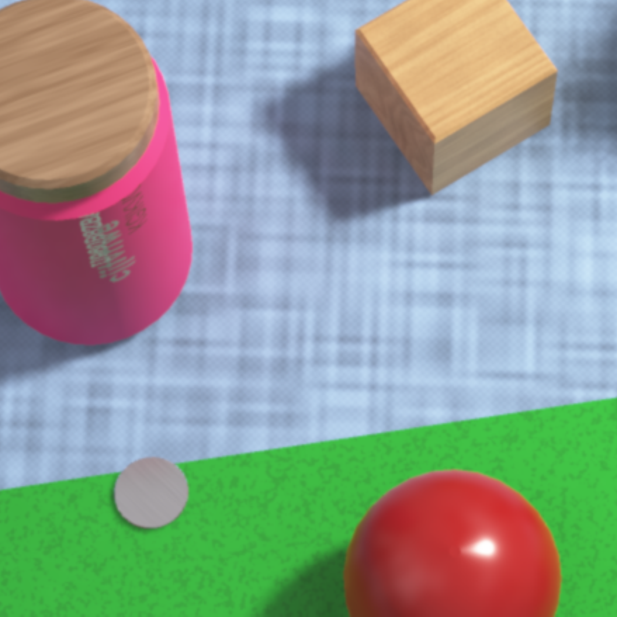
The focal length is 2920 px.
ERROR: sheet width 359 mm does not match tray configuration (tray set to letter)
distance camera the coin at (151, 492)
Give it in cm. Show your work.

Actual span ≈ 2.3 cm
Edges: (114, 493), (187, 493)
Apparent span = 187 - 114 = 73 px
Depth = focal length × actual span / apparent span = 2920 × 2.3 / 73 = 92.0 cm
